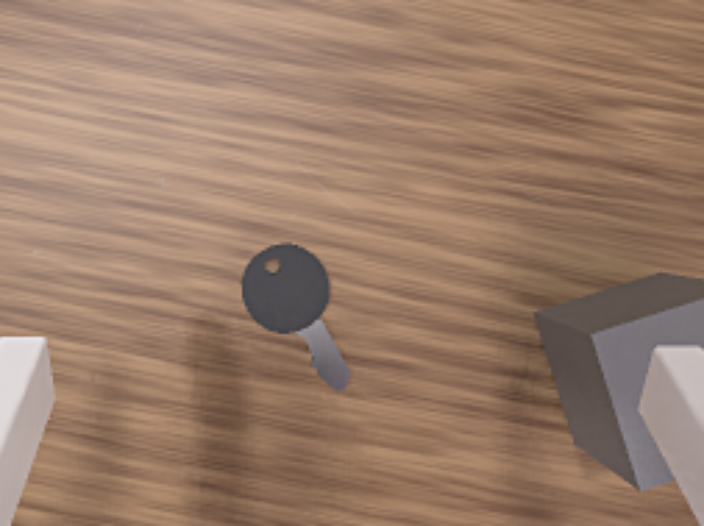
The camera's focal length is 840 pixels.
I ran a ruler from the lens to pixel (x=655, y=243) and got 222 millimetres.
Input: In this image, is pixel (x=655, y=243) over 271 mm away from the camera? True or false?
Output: false
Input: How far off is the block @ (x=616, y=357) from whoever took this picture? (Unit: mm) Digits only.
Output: 187
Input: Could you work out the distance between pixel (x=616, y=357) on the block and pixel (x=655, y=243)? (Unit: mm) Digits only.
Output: 48
